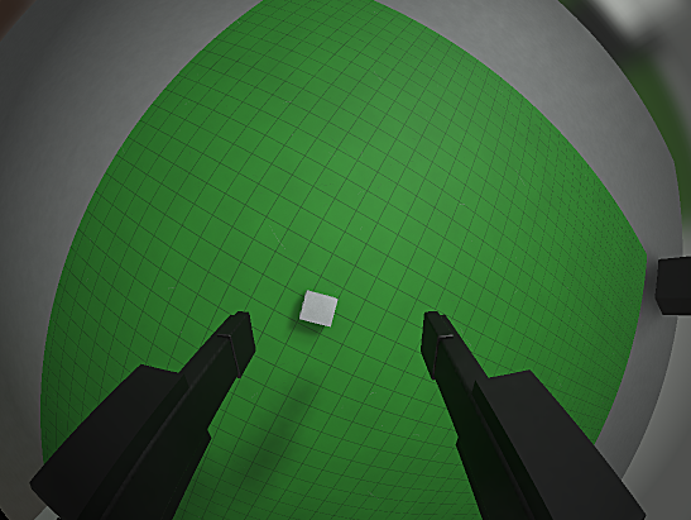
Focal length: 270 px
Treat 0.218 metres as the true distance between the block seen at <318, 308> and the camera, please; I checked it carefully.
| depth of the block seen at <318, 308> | 0.218 metres |
